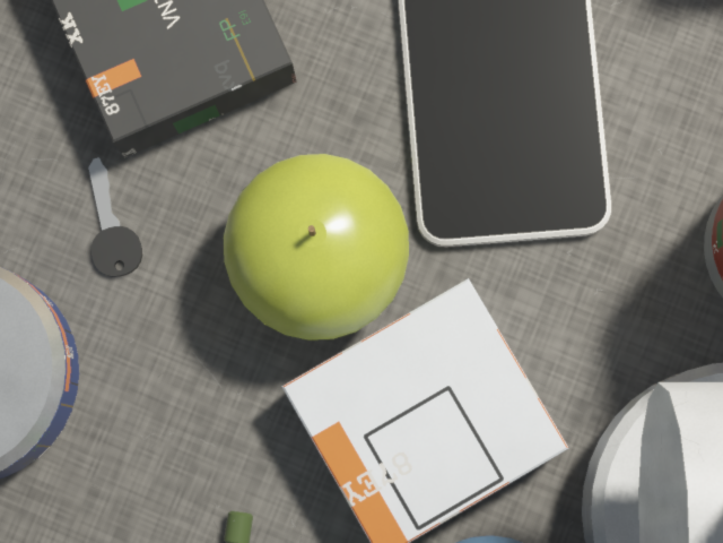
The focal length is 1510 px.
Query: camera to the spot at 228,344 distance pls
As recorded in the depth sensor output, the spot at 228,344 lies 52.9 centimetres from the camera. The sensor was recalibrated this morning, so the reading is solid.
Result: I'll go with the given 52.9 centimetres.
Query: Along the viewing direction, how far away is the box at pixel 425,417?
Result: 49.9 centimetres.
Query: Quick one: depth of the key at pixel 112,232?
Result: The depth is 53.2 centimetres.
